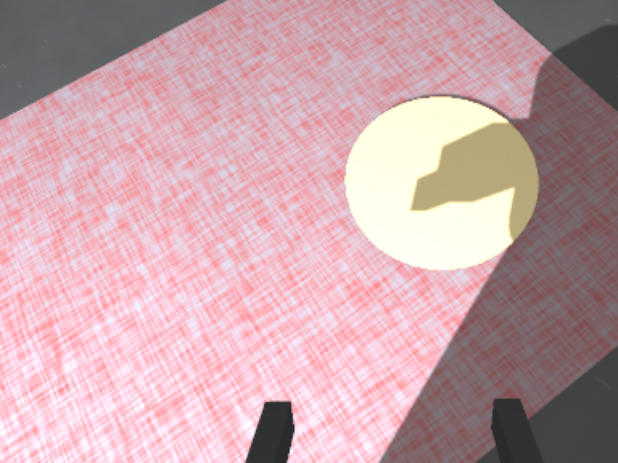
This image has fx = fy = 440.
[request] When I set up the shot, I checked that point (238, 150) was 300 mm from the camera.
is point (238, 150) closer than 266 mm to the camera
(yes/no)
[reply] No.
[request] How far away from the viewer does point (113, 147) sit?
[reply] Around 320 mm.
